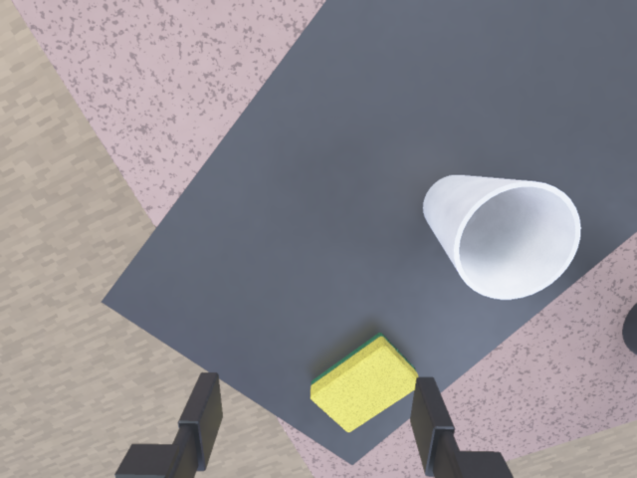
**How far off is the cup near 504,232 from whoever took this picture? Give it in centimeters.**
27.7 cm

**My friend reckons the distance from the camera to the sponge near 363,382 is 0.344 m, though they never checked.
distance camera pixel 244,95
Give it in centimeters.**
28.5 cm

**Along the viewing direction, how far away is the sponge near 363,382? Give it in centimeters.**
34.9 cm

